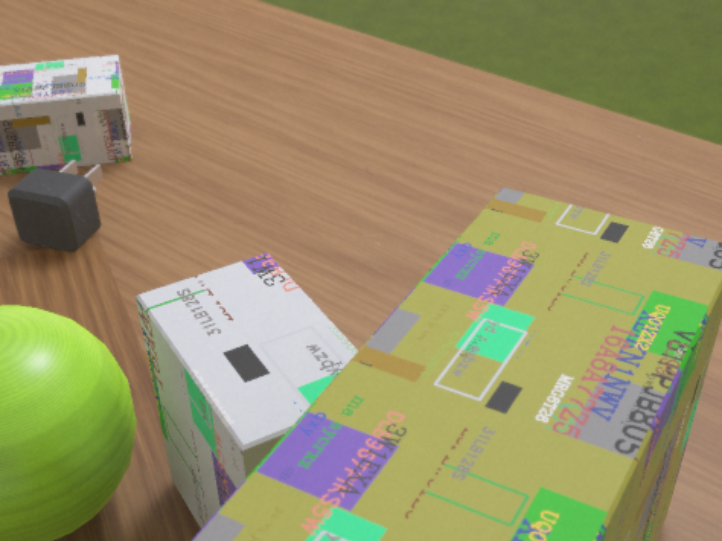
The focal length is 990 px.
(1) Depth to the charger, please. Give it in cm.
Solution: The range from the camera to the charger is 40.4 cm.
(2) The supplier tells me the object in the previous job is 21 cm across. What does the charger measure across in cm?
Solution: The width across the charger works out to 3.5 cm.
